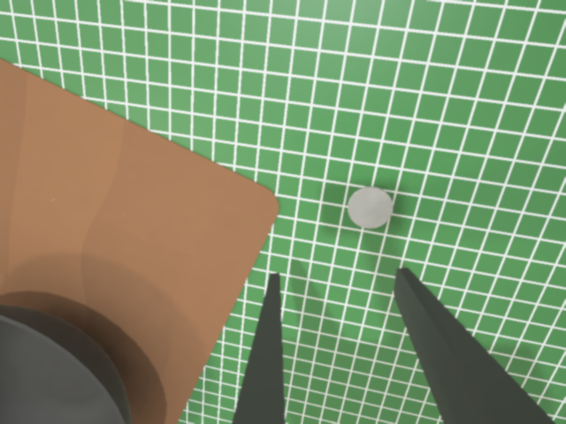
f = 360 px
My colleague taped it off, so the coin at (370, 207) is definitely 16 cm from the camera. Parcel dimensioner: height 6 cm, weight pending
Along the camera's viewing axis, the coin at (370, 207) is 16 cm out.
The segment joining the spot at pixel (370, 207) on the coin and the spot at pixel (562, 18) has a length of 9.4 cm.
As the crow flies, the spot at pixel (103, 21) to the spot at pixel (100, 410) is 23.3 cm.
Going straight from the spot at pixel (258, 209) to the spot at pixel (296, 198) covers 1.9 cm.
